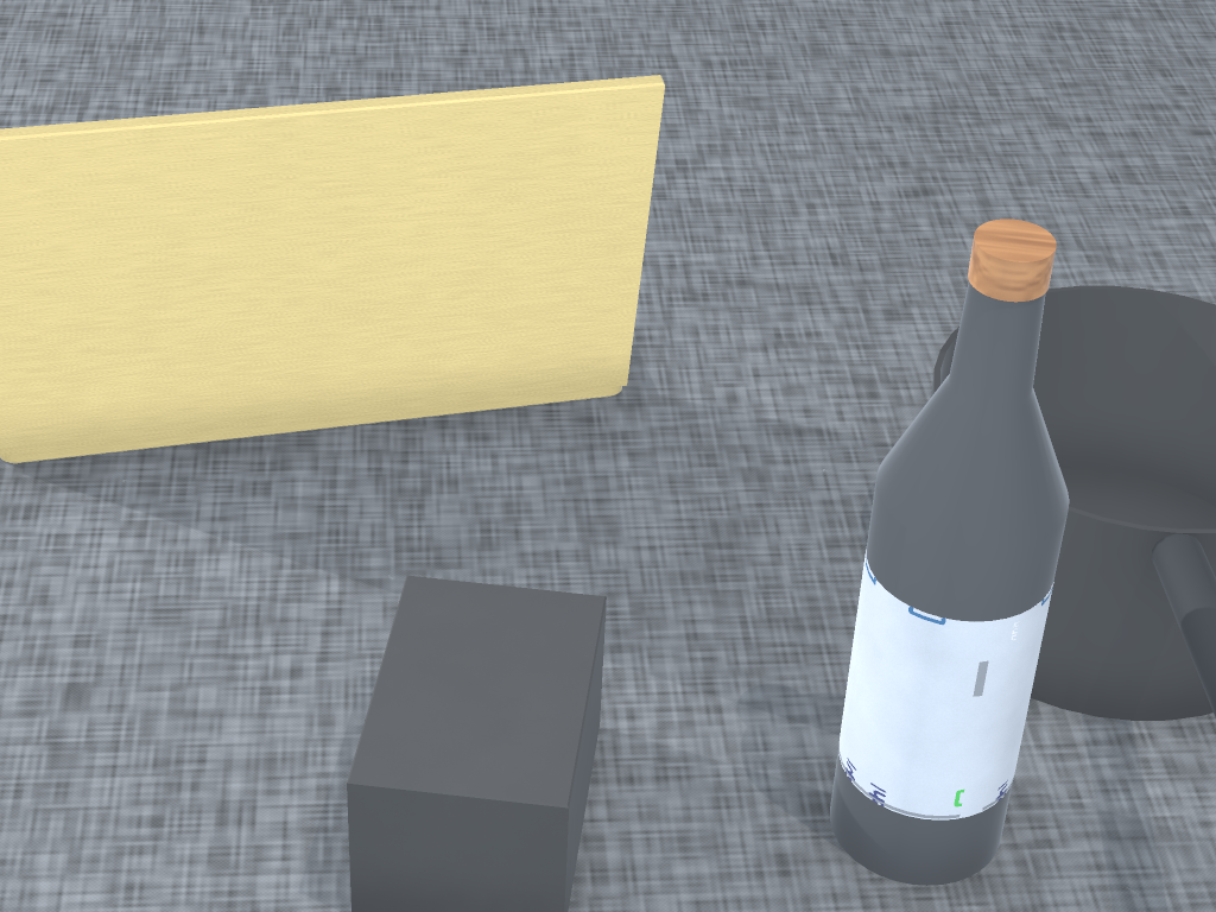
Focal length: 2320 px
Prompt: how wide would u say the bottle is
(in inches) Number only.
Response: 2.9

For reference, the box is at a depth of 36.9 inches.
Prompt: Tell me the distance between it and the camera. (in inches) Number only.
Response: 36.9

